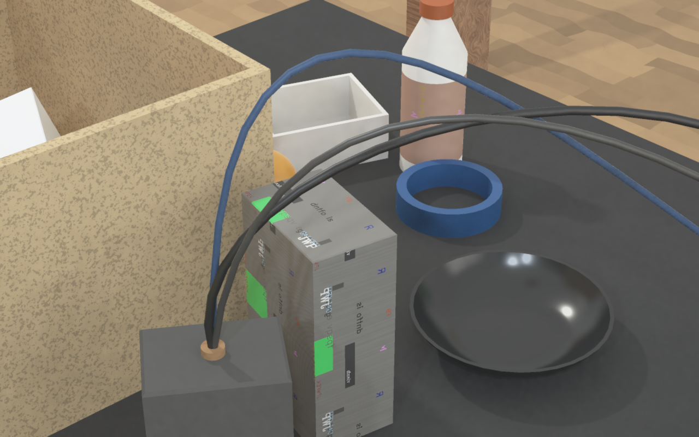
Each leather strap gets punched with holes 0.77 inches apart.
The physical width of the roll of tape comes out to 3.6 inches.
